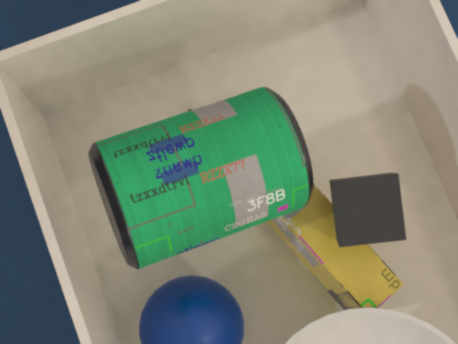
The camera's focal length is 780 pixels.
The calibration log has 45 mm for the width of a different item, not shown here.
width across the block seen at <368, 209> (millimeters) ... 37
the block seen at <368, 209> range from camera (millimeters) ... 433
